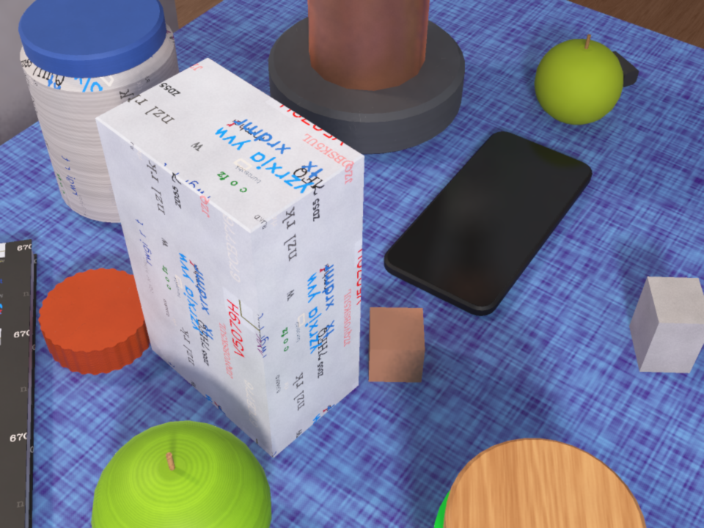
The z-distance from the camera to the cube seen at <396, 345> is 482 mm.
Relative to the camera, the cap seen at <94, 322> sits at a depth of 502 mm.
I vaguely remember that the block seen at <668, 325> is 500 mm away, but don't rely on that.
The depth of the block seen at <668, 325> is 478 mm.
